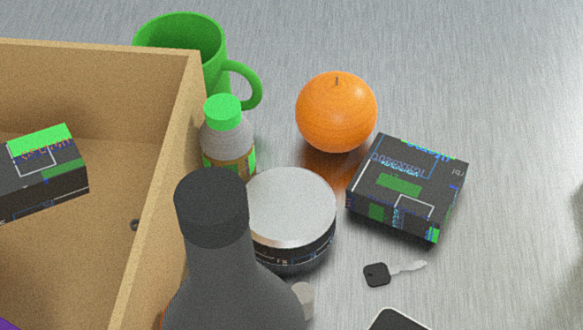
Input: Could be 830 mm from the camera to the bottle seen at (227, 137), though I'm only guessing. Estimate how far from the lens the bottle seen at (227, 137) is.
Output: 621 mm
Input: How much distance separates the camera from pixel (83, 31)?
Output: 833 mm
